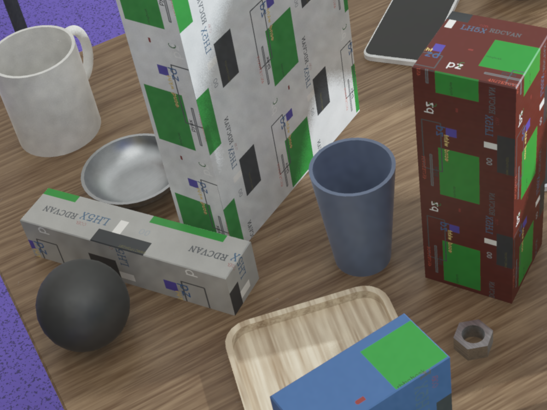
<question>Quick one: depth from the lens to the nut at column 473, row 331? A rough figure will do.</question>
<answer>~0.78 m.</answer>
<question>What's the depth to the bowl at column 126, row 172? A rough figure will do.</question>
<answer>~0.98 m.</answer>
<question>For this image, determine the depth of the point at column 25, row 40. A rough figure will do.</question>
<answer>~1.01 m.</answer>
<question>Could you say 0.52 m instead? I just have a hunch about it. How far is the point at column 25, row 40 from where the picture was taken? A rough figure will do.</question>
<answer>~1.01 m.</answer>
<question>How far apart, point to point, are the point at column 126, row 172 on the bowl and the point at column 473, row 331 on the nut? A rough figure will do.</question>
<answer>~0.37 m.</answer>
